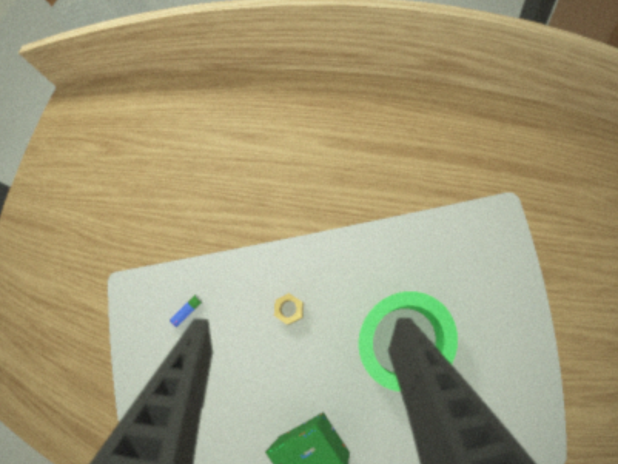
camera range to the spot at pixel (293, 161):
19.1 inches
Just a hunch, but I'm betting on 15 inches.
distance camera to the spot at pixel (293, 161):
19.1 inches
